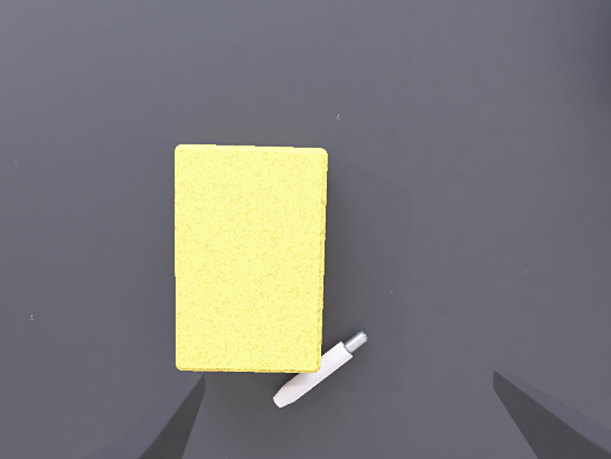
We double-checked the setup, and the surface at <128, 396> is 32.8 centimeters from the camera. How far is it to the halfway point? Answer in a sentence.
Going by the figure you gave, it's 16.4 centimeters.
